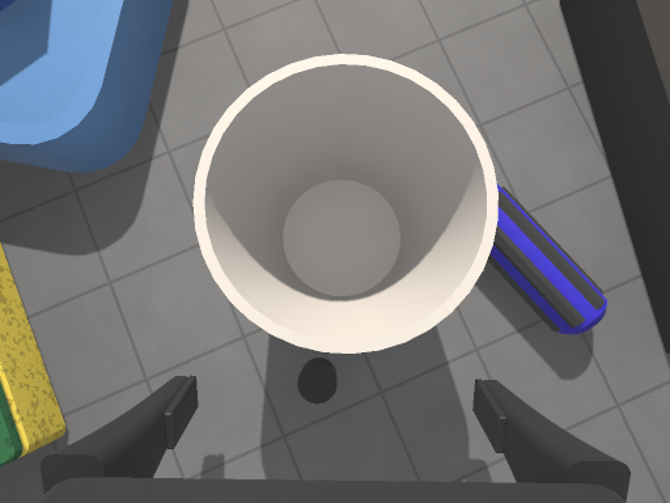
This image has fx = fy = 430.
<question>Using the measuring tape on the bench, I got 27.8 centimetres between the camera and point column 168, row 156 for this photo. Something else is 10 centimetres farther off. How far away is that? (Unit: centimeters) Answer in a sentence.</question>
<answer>Going by the figure you gave, it's 37.8 centimetres.</answer>
